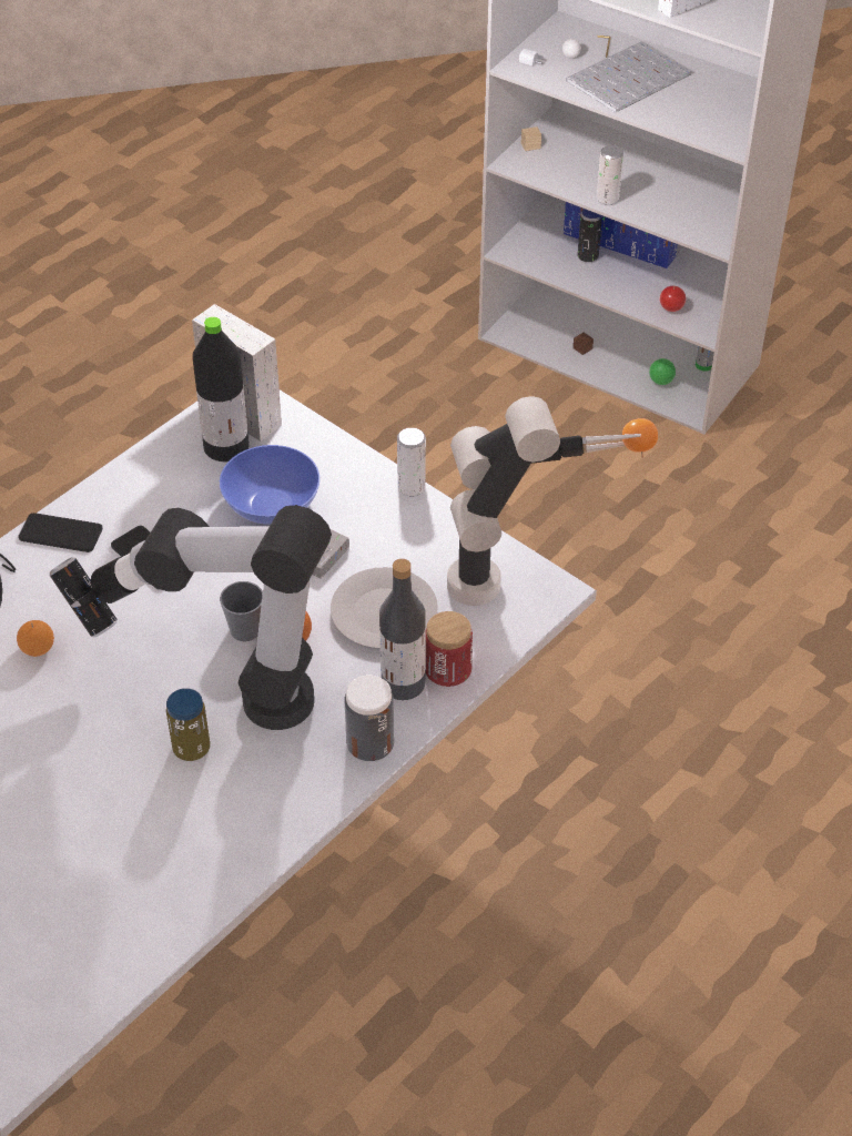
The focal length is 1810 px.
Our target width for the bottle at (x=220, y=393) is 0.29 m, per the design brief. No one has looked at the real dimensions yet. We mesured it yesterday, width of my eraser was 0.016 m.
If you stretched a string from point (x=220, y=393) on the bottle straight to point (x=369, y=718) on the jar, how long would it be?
0.77 m
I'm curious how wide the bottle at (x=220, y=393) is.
0.09 m
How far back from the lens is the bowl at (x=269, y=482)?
3.42 m
